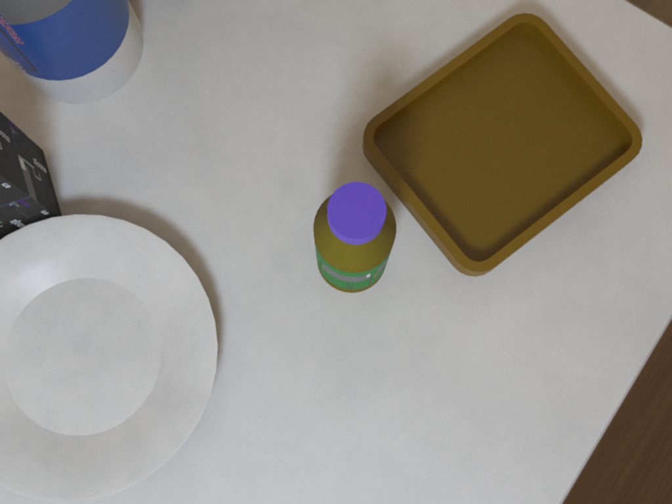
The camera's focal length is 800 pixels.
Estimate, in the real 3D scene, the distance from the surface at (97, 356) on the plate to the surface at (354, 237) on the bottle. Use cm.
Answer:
21.1cm.
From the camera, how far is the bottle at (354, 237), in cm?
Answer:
40.5cm.
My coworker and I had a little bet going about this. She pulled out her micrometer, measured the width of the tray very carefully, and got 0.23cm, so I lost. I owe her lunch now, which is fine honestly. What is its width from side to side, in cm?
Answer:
0.23cm can't be right. It looks like about 15.6cm.
